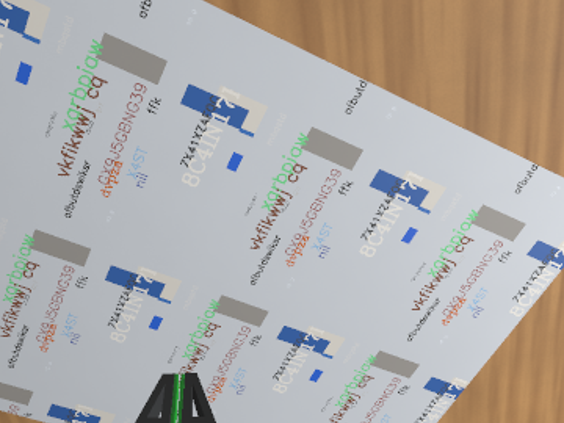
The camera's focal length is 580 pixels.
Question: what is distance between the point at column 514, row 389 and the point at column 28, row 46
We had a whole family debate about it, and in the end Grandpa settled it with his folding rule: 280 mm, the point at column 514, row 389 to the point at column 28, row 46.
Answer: 280 mm

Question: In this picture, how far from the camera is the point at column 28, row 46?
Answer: 201 mm

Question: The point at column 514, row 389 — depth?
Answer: 309 mm

